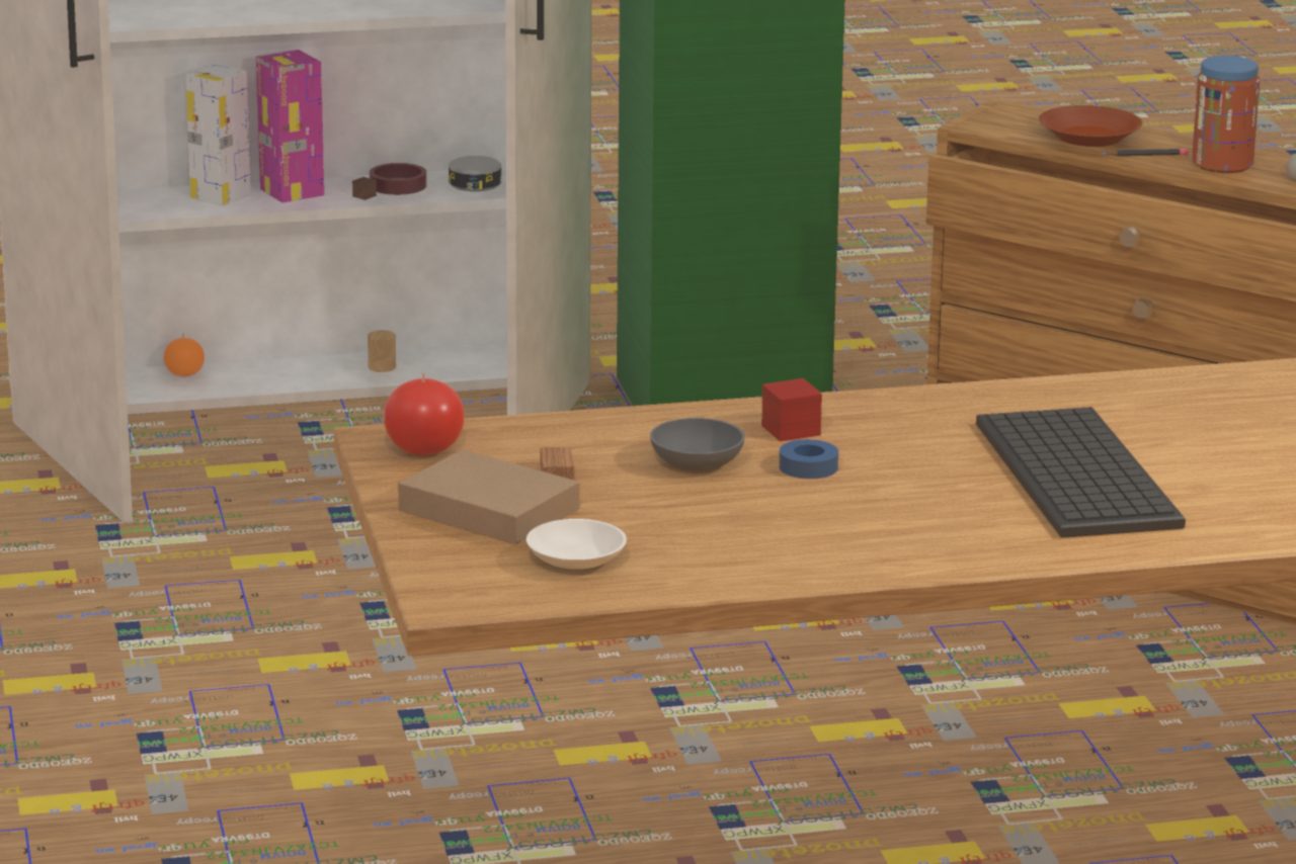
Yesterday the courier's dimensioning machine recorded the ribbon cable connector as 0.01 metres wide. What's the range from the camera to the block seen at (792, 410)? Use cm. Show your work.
Physical size ≈ 6.4 cm
Edges: (761, 410), (821, 410)
Apparent size = 821 − 761 = 60 px
Focal length ≈ 3670 px
Depth = focal length × physical size / apparent size = 3670 × 6.4 / 60 = 391.5 cm
